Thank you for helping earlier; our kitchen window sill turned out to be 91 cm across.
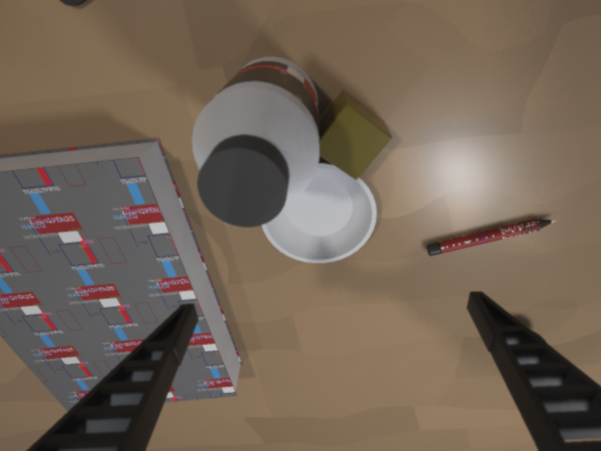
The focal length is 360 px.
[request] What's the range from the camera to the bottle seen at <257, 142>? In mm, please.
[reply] Approximately 123 millimetres
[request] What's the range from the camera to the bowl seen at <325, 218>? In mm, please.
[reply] Approximately 254 millimetres
